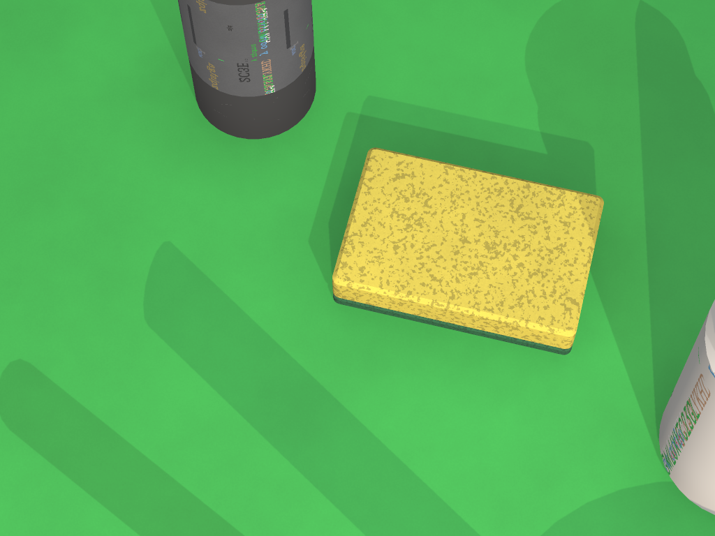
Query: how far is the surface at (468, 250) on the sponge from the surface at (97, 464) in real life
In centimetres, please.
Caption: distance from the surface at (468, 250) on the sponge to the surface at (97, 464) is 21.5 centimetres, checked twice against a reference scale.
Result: Based on your figure, 21.5 cm.
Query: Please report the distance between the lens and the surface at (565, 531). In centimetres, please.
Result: It's 82.4 cm away.
